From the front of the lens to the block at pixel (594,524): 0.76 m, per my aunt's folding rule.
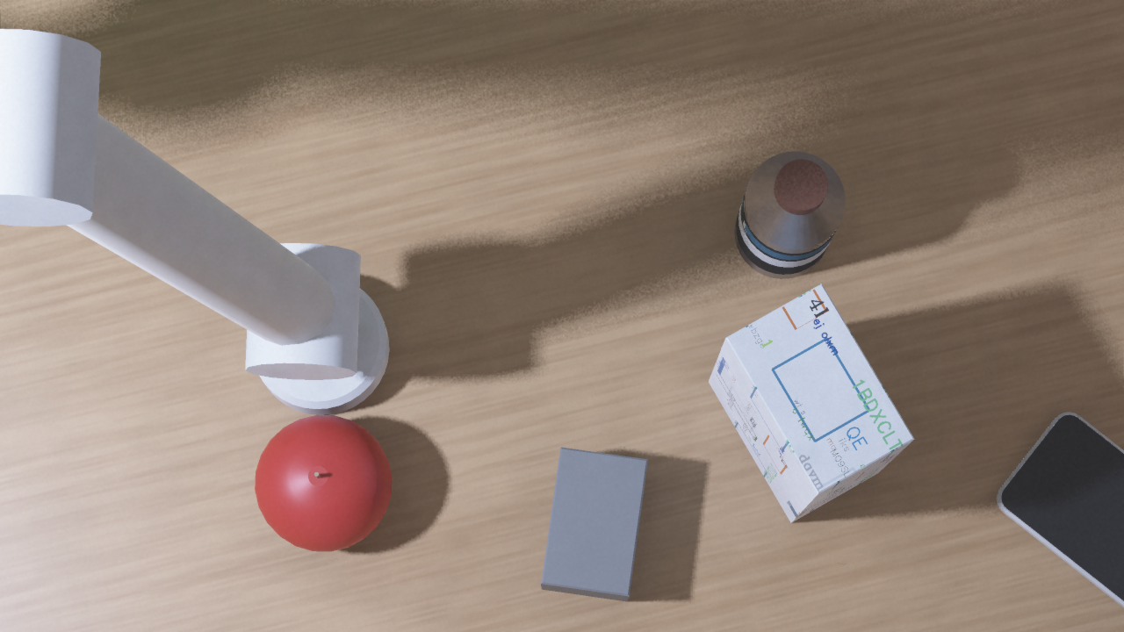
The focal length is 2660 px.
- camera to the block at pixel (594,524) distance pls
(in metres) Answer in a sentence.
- No need to estimate: it's 0.76m.
